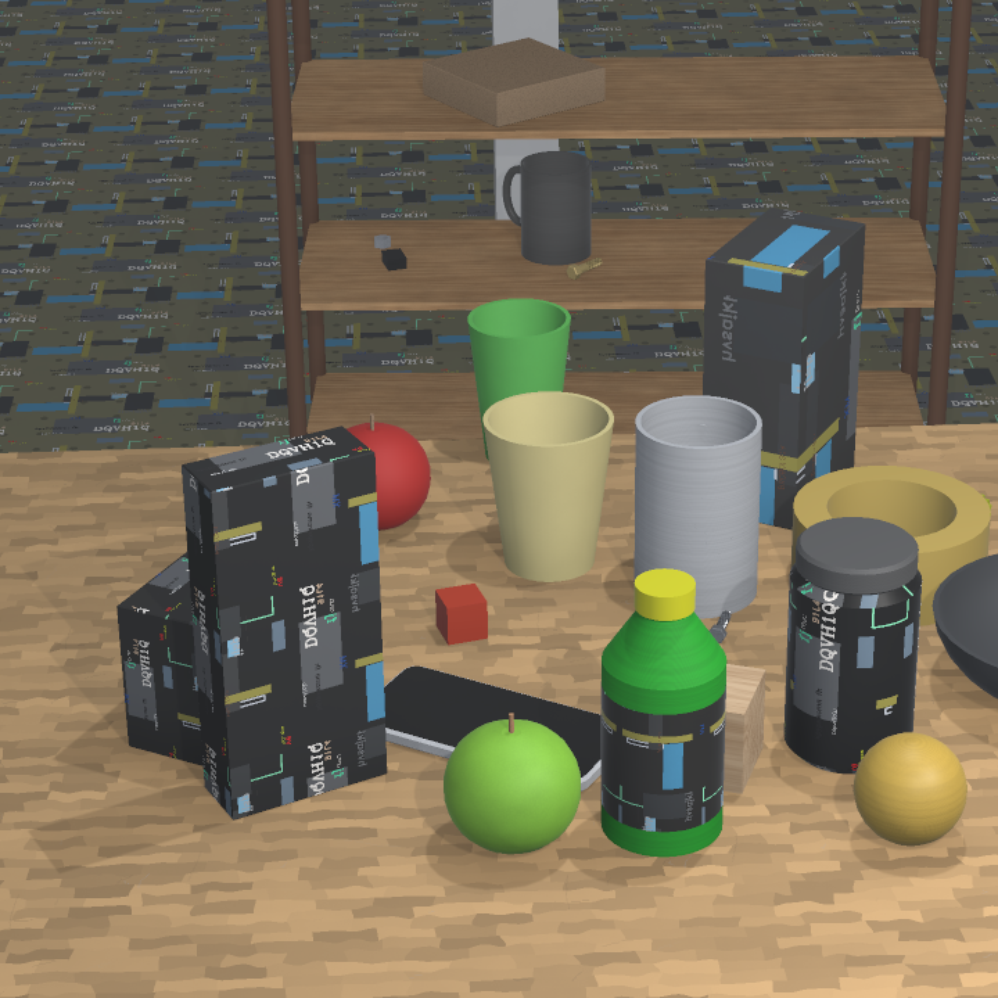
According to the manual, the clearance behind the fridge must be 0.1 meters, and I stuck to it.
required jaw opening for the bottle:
0.06 meters
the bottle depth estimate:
1.37 meters
